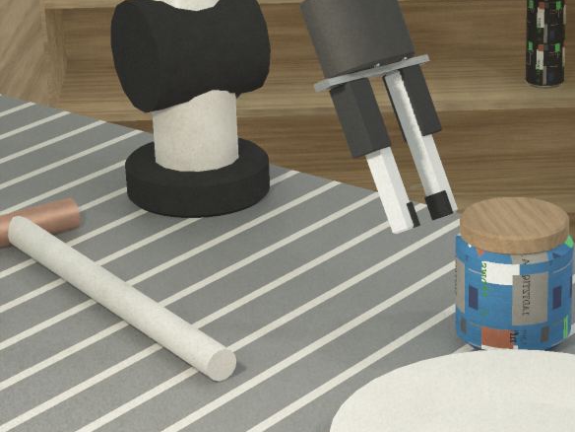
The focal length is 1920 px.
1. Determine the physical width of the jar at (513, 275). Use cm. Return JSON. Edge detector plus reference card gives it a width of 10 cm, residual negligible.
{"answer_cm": 10}
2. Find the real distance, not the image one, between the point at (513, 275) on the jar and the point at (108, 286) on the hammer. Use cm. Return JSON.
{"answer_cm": 37}
